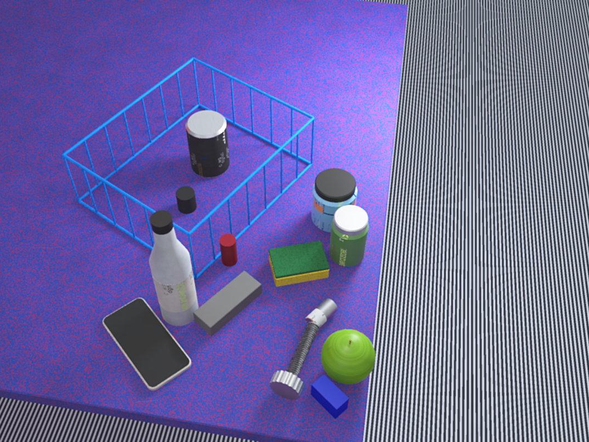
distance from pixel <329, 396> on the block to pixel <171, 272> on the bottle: 28.8 cm
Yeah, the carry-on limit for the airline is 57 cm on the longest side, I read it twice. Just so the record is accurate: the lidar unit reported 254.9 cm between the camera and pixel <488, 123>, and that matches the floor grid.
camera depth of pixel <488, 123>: 254.9 cm
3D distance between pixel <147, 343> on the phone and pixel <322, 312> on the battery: 27.8 cm
